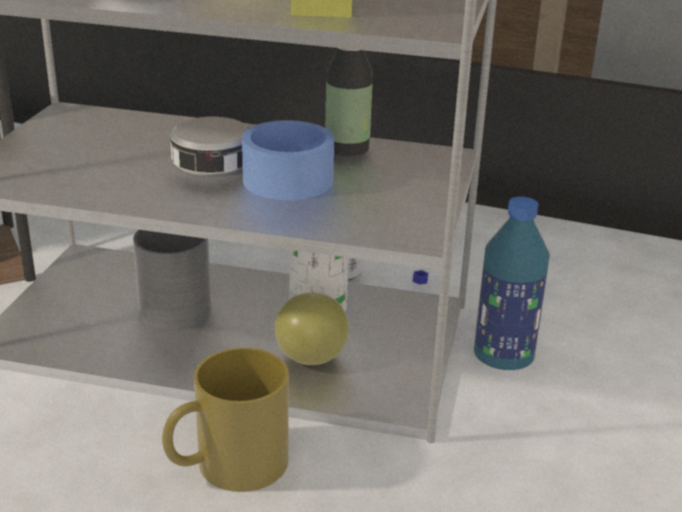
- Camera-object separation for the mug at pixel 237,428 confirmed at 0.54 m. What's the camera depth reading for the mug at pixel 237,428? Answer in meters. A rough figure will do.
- 0.54 m
